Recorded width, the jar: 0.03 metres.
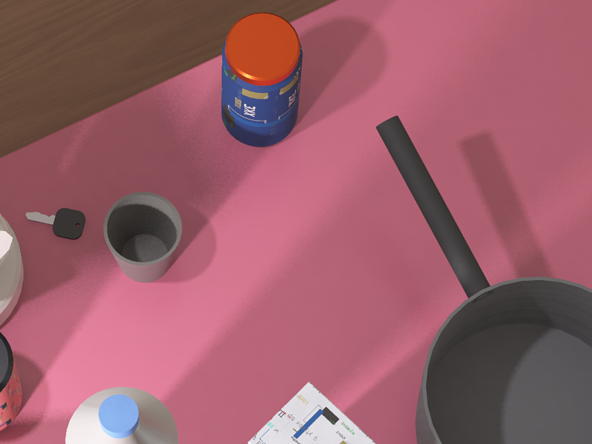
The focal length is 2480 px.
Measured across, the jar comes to 0.03 metres.
